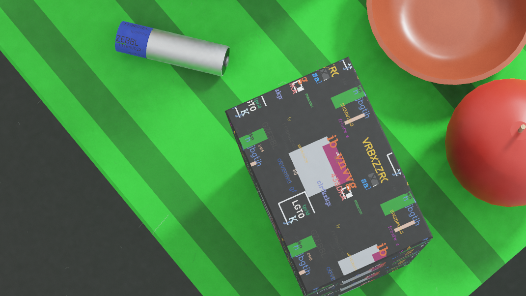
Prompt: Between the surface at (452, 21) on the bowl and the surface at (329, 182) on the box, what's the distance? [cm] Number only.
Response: 19.8

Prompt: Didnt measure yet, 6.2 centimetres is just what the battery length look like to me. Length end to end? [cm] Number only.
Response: 6.7

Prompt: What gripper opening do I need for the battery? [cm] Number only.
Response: 1.8

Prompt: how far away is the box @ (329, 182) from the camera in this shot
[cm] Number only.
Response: 51.6

